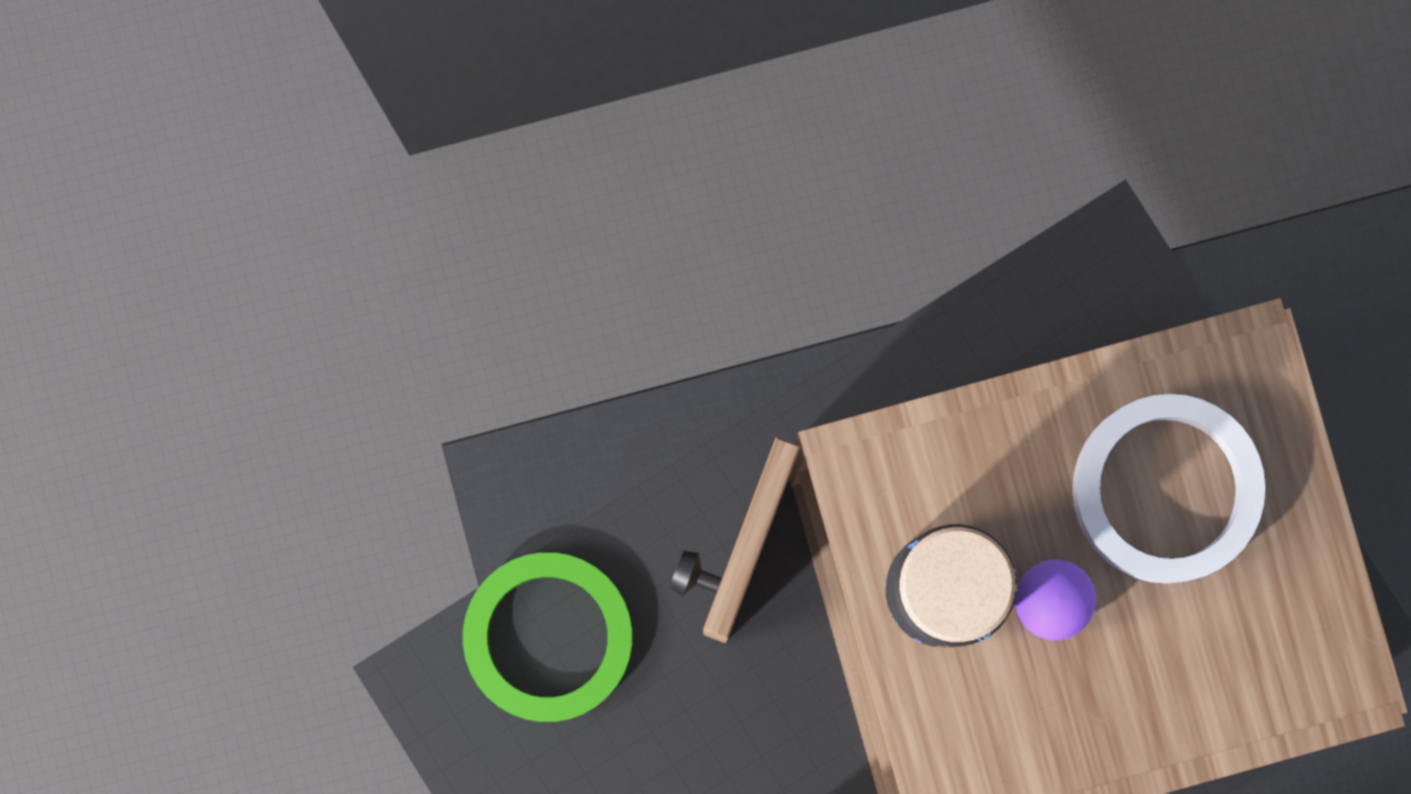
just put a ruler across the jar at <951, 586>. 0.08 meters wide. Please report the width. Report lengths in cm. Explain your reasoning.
Real size = 8.0 cm (as stated)
There's nothing to calculate: the width is 8.0 cm.
